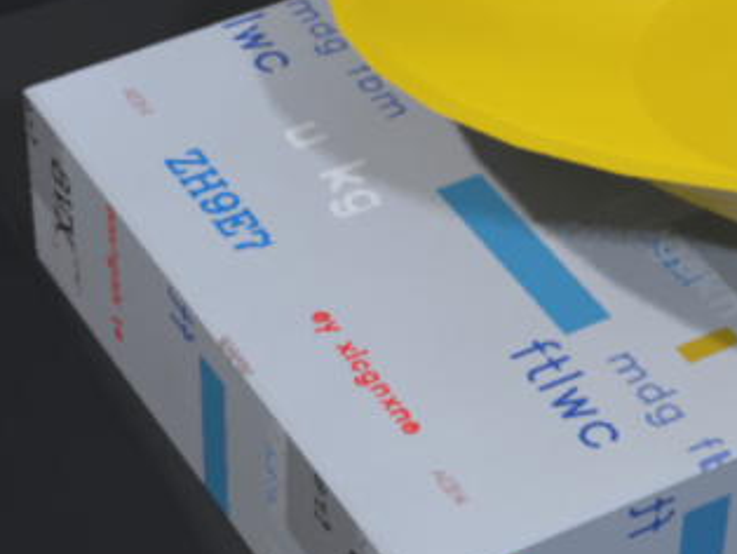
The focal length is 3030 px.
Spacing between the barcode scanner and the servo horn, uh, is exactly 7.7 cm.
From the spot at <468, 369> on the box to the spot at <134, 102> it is 6 cm.
